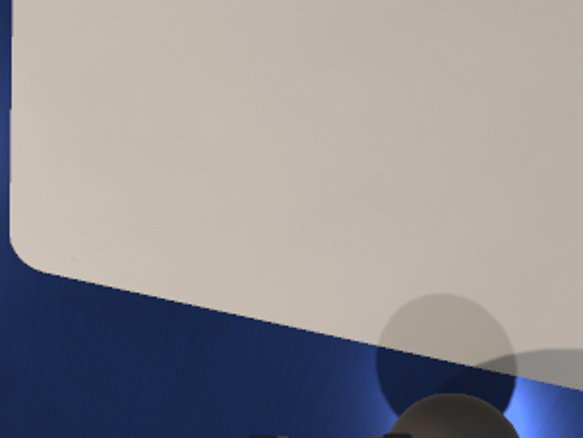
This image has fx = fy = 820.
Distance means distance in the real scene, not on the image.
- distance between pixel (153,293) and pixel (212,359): 0.028 m
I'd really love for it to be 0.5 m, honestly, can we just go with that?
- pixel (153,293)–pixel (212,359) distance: 0.028 m
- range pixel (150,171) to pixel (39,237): 0.043 m
